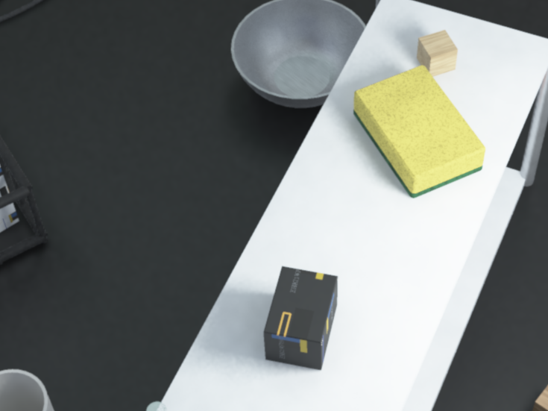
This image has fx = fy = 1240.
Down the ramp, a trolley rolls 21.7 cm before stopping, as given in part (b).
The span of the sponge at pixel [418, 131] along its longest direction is 11.3 cm.
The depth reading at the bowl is 145 cm.
